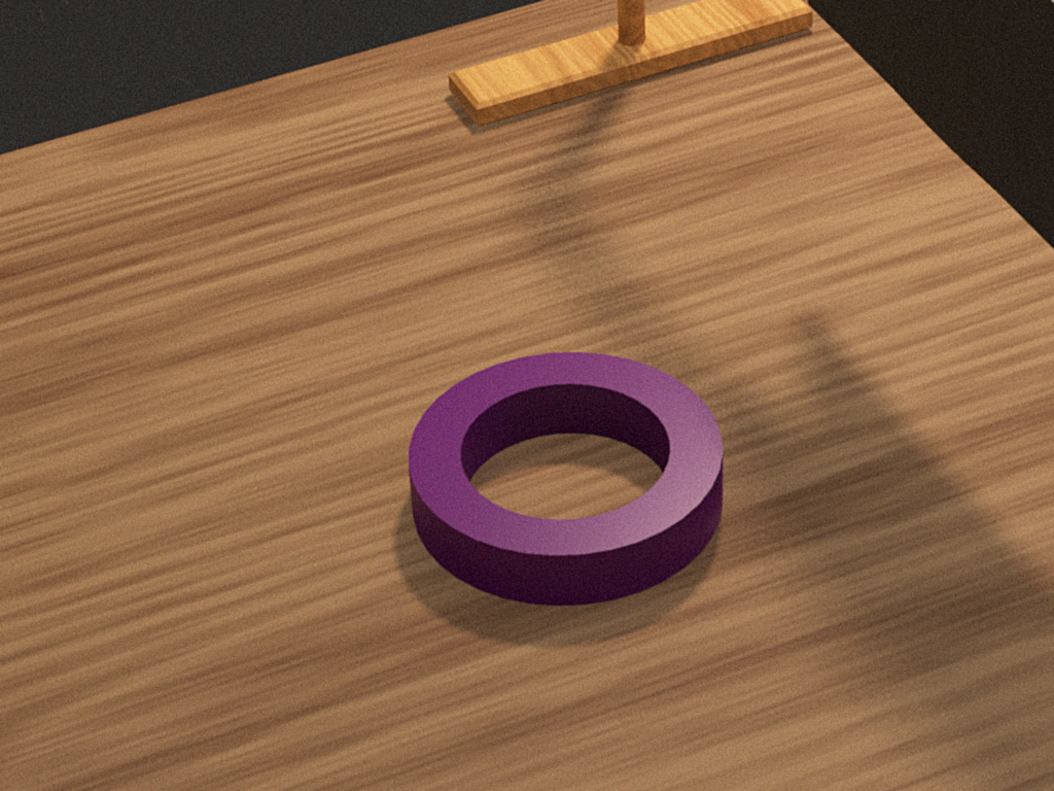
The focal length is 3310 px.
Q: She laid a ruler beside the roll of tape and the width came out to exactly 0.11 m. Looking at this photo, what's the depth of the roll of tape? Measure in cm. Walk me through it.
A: Physical size ~ 11.0 cm, as given
Edges: (410, 478), (722, 478)
Apparent size = 722 - 410 = 312 px
Distance from the camera = focal length * physical size / apparent size = 3310 * 11.0 / 312 = 116.7 cm
